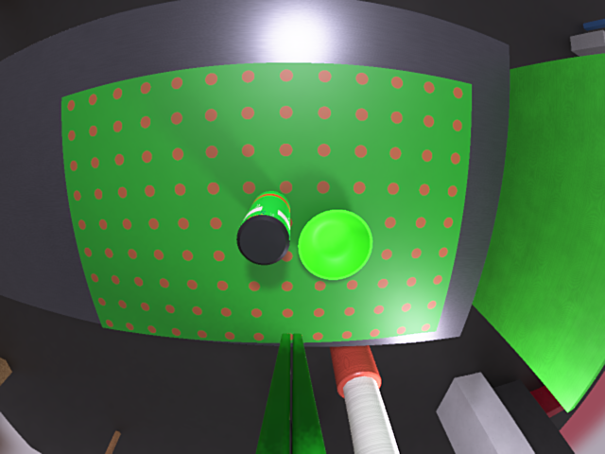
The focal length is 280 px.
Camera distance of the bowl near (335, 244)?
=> The camera is 0.415 meters from the bowl near (335, 244).
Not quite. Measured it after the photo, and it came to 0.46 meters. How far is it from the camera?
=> I'll go with the given 0.46 meters.
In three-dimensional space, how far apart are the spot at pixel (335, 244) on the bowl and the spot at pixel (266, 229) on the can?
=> 0.189 meters
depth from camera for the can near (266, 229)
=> That's 0.297 meters.
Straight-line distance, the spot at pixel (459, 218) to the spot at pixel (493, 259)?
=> 0.29 meters
